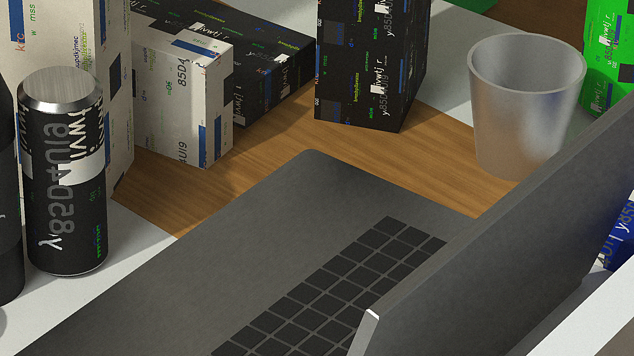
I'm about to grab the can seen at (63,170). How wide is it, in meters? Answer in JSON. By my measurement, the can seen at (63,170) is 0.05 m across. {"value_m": 0.05}
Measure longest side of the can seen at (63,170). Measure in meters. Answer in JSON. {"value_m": 0.13}
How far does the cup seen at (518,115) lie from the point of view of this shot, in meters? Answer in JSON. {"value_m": 1.3}
